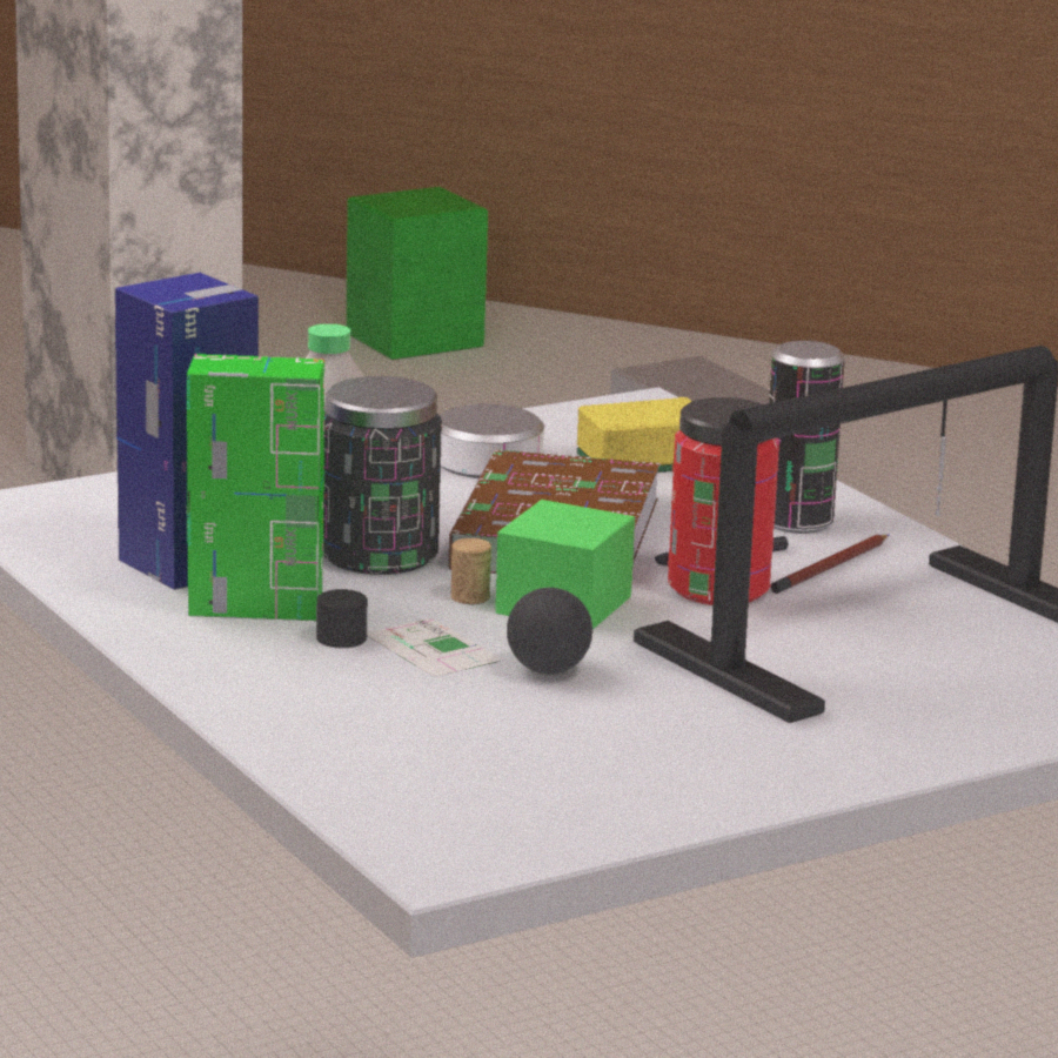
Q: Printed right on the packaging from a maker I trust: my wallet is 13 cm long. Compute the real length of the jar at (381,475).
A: The span of the jar at (381,475) along its longest direction is 14 cm.
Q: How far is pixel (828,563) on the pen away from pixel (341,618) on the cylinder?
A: Taking depth into account, pixel (828,563) on the pen and pixel (341,618) on the cylinder are 38 cm apart.
